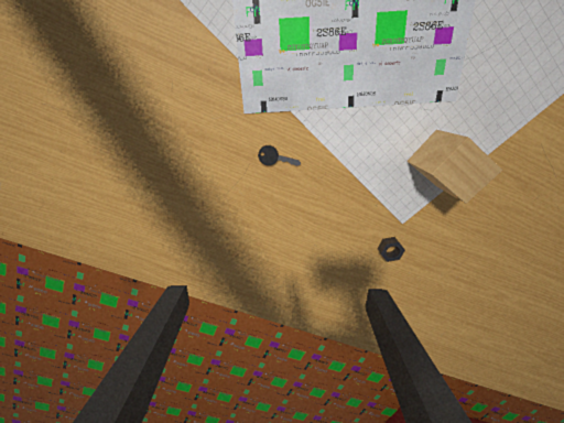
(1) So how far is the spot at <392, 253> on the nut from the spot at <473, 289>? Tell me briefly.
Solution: Around 135 millimetres.
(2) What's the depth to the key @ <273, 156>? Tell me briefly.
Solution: 284 millimetres or so.
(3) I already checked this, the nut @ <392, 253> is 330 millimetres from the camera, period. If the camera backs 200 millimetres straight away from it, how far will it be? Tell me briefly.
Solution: Going by the figure you gave, it's 530 millimetres.
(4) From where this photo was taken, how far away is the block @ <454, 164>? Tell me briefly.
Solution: 237 millimetres from the camera.
